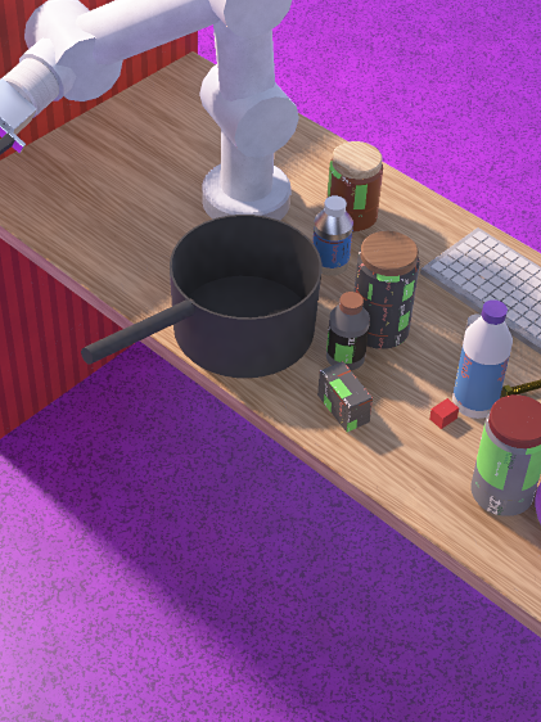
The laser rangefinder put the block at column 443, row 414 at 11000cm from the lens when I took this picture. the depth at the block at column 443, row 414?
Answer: It looks closer to 171cm, so I'd double-check that 11000cm.
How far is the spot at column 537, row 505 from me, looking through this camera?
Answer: 160cm
